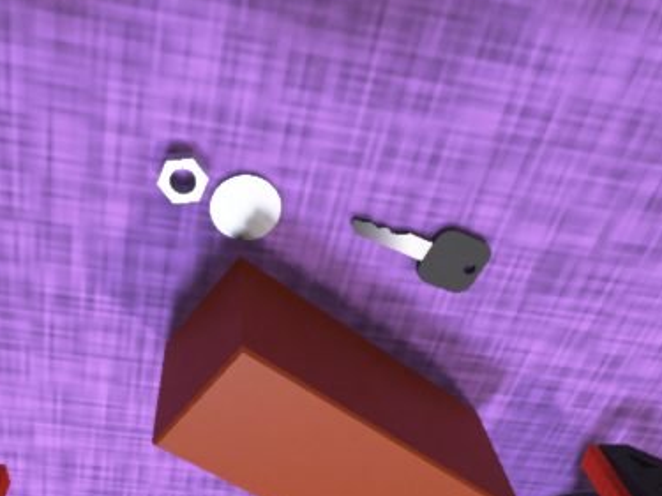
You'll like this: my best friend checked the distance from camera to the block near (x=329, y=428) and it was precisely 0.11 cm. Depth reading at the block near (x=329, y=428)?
0.11 cm can't be right. It looks like about 18.3 cm.
